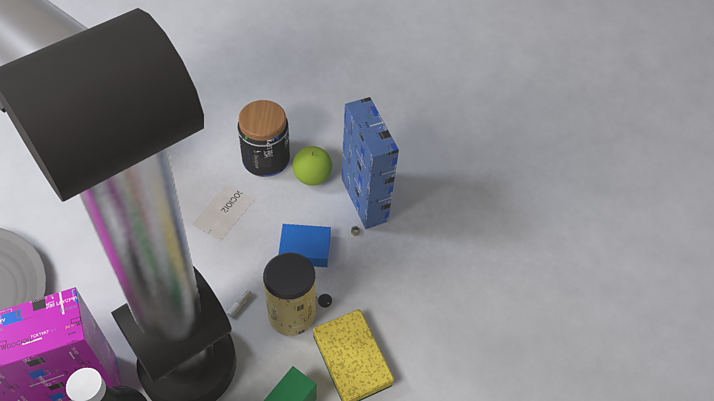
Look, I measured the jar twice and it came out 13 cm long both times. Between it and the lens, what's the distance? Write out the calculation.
Physical span = 13.0 cm, as given
Opposite edges: (261, 100), (265, 176)
Span in pixels = sqrt((265 - 261)^2 + (176 - 100)^2) = 76 px
Focal length ≈ 730 px
Distance from the camera = focal length * physical span / span in pixels = 730 * 13.0 / 76 = 124.9 cm
